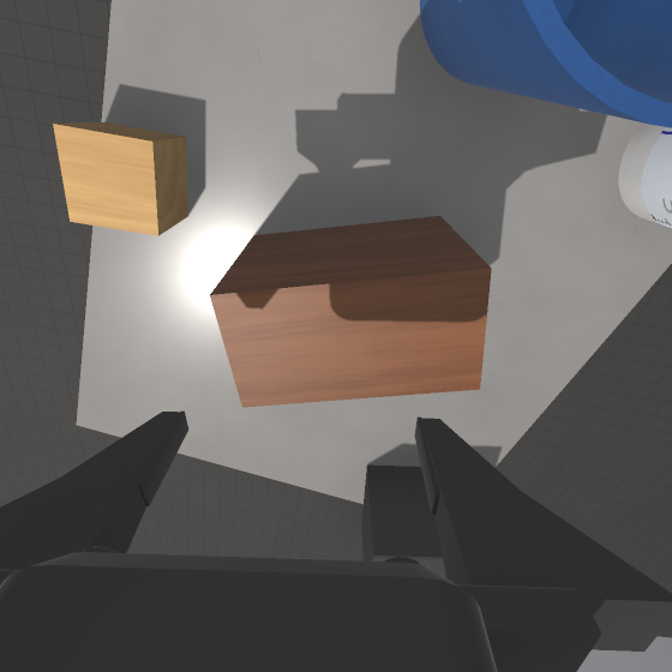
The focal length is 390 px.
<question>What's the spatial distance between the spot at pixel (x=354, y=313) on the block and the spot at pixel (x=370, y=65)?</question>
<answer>About 4 inches.</answer>
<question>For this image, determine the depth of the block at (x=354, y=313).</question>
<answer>About 4.9 inches.</answer>
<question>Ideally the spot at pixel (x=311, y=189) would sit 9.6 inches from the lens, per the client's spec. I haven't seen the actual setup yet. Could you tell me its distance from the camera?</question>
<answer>About 6.8 inches.</answer>
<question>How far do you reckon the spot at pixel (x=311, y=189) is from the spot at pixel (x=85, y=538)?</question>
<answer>About 5.9 inches.</answer>
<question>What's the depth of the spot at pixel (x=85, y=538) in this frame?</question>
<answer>About 2.5 inches.</answer>
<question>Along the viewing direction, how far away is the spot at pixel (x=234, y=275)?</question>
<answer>About 5.3 inches.</answer>
